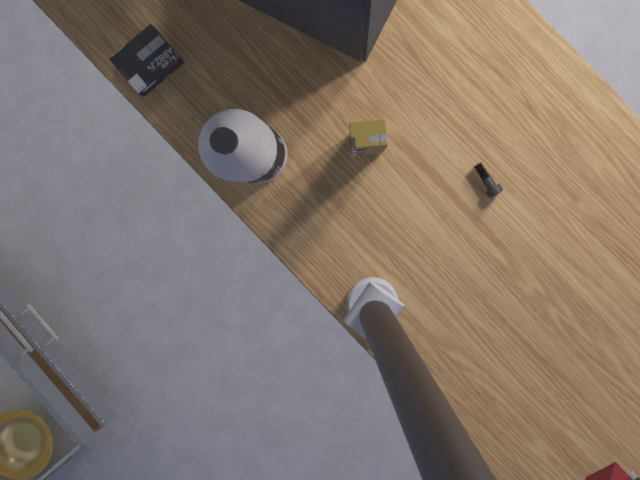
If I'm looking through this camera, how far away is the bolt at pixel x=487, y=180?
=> 111.1 cm
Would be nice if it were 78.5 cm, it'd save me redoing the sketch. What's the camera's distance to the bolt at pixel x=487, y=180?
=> 111.1 cm
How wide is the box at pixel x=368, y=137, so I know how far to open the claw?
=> 4.6 cm
